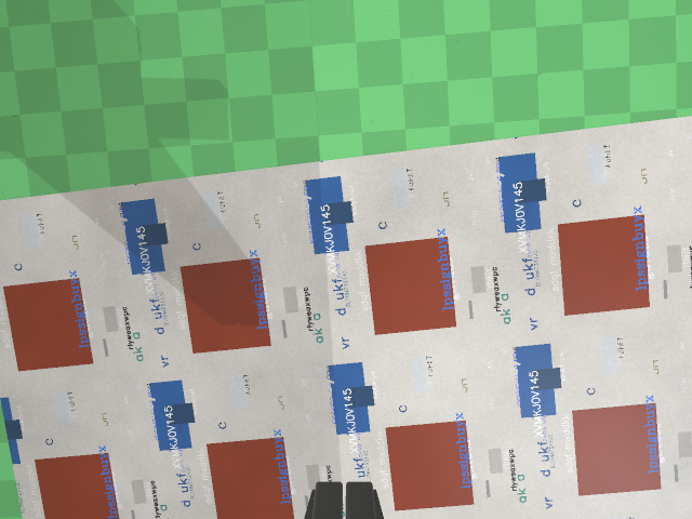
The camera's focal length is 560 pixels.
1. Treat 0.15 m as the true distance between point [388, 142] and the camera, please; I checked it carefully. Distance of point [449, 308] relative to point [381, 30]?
Approx. 0.076 m.
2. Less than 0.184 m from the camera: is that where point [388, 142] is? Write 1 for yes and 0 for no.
1
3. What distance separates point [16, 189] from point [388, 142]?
Approx. 0.104 m.
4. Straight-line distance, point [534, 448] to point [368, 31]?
Approx. 0.122 m.
